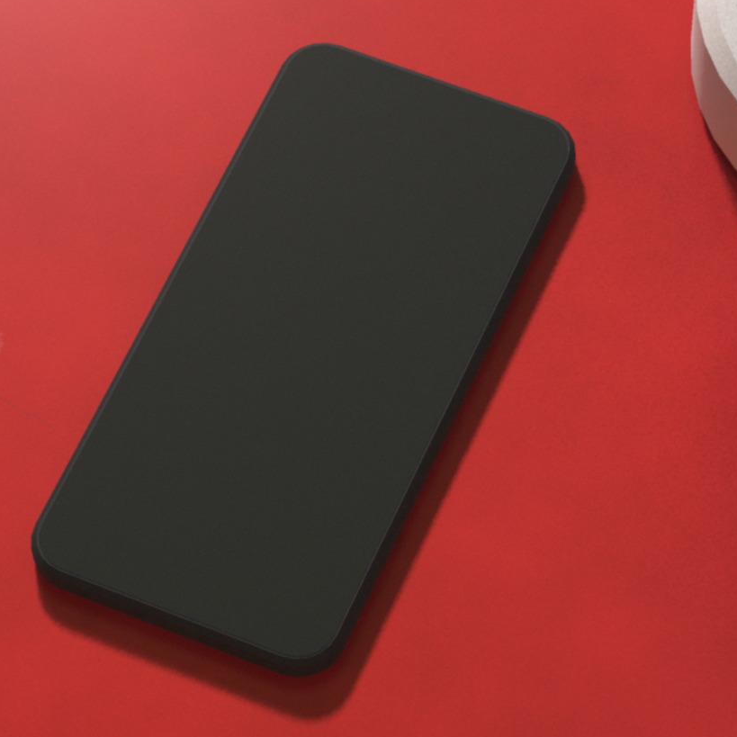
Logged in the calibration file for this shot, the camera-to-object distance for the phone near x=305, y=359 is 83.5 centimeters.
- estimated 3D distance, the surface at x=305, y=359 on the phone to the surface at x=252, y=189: 4.7 centimeters
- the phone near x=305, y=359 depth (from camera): 83.5 centimeters
